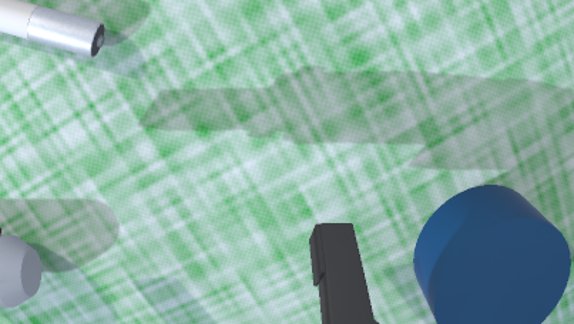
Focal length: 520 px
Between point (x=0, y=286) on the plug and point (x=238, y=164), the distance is 84 millimeters.
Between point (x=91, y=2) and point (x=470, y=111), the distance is 119 millimeters.
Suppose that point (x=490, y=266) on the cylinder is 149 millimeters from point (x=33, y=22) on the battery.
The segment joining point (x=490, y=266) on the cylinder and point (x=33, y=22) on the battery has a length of 149 millimeters.
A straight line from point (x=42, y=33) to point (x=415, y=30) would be 107 millimeters long.
